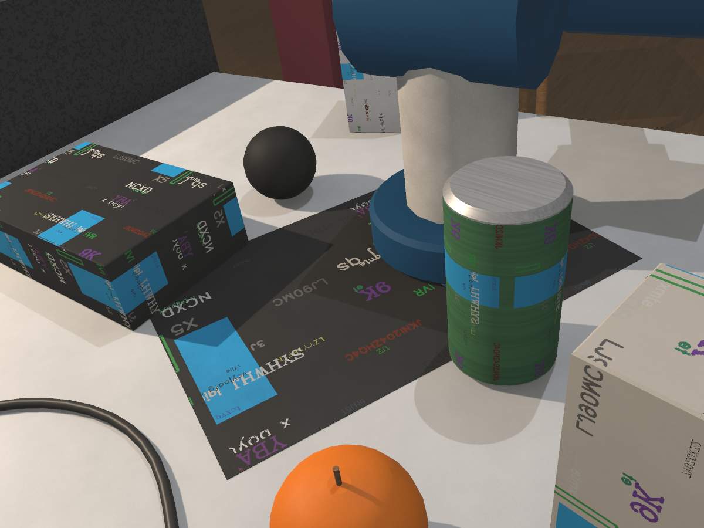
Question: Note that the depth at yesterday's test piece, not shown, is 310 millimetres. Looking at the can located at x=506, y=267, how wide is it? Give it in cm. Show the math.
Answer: Distance ≈ 33.5 cm
Edges: (445, 271), (565, 271)
Apparent size = 565 - 445 = 120 px
Focal length ≈ 620 px
Real size = distance * apparent size / focal length = 33.5 * 120 / 620 = 6.5 cm
